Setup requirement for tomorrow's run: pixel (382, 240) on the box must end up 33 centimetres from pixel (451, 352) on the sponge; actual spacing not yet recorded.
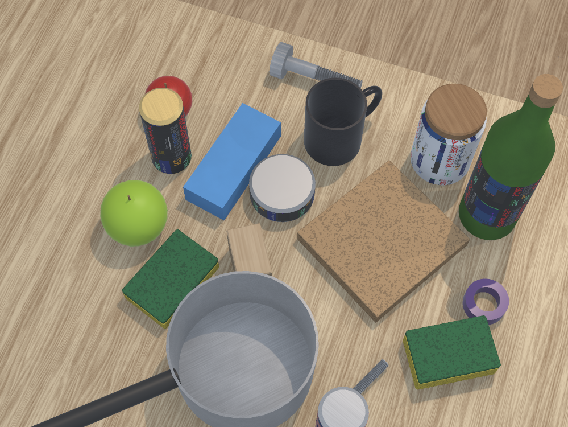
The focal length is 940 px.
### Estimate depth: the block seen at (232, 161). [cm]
121.2

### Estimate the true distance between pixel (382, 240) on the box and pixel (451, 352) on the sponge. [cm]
16.6

